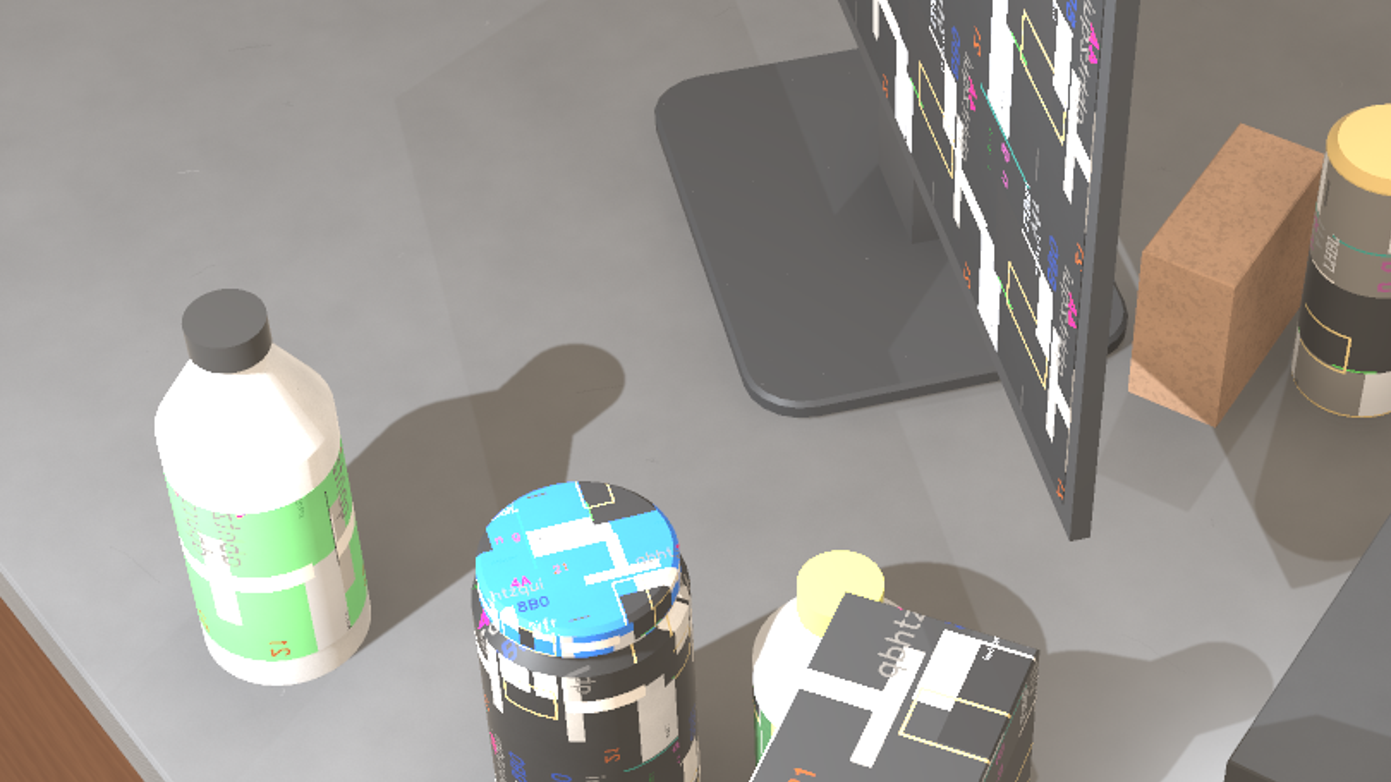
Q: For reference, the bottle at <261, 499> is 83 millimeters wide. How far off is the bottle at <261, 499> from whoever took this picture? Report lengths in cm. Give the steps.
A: Real size = 8.3 cm (your figure)
Edges: (172, 503), (346, 468)
Size in pixels = √((346 - 172)² + (503 - 468)²) = 177 px
Focal length ≈ 2960 px
Depth = focal length × real size / size in pixels = 2960 × 8.3 / 177 = 138.8 cm
